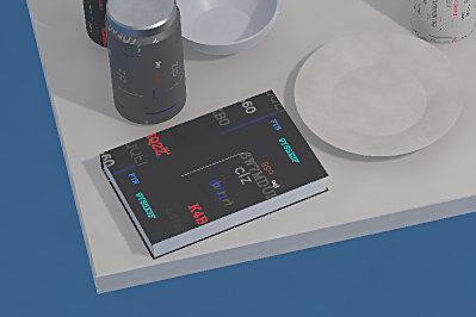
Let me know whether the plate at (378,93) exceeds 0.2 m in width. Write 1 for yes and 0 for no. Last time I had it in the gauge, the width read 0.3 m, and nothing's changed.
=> 1
